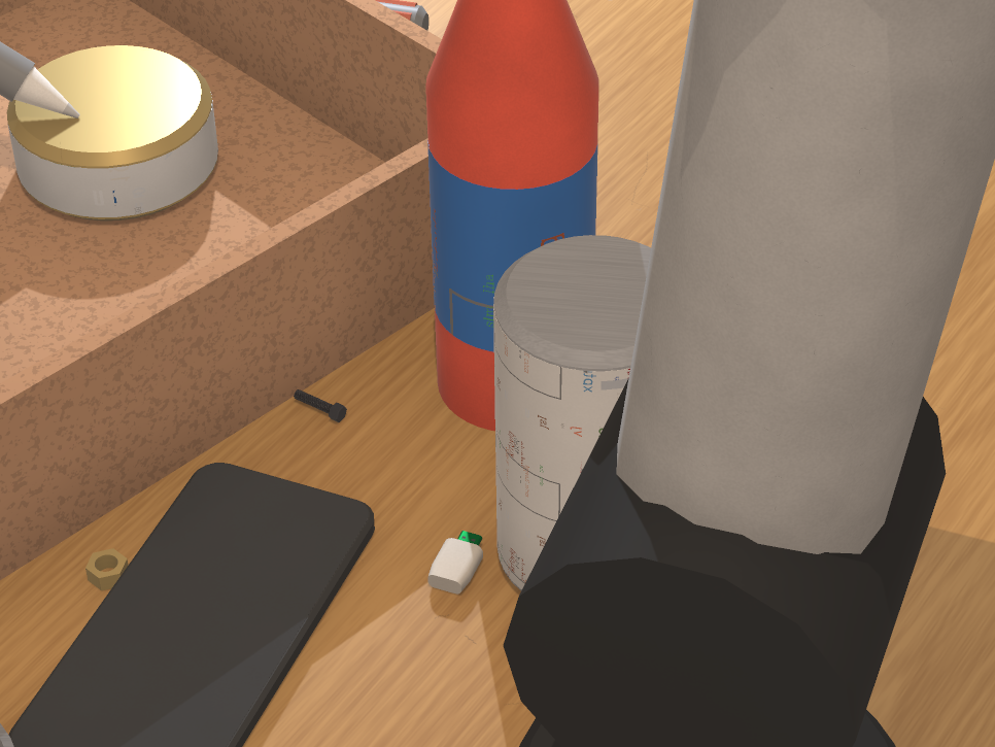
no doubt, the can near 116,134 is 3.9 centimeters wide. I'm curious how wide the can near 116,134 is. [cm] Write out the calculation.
Actual size ≈ 3.9 cm (from the question)
No estimate is needed, so the answer is 3.9 cm.
